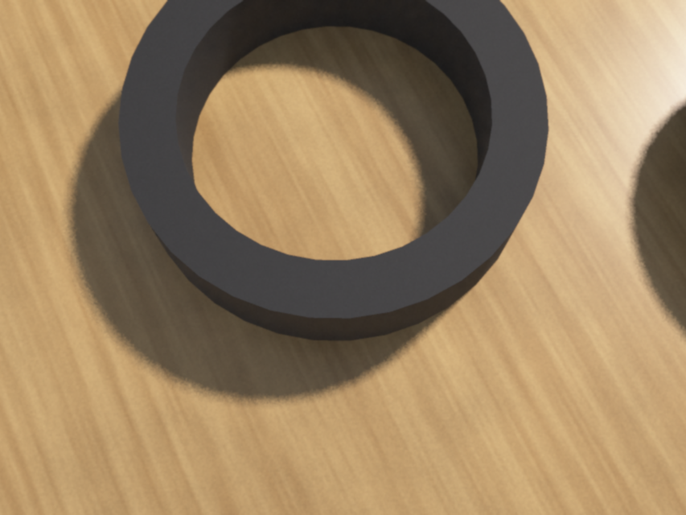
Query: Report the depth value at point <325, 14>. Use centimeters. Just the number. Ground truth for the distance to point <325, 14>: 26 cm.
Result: 26
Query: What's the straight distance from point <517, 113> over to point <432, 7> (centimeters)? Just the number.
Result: 3.9
